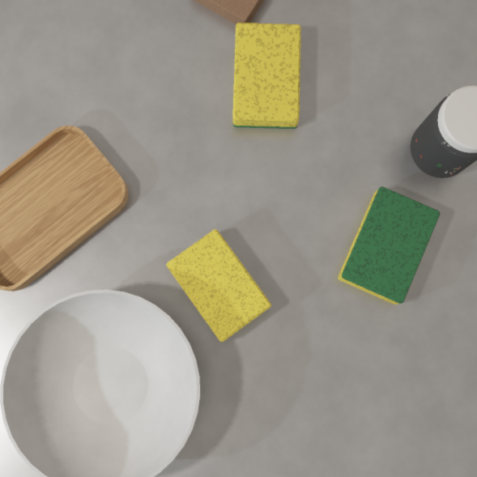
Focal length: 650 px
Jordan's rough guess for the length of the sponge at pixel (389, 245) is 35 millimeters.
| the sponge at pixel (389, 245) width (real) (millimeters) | 68 |
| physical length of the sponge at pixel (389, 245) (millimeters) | 103 |
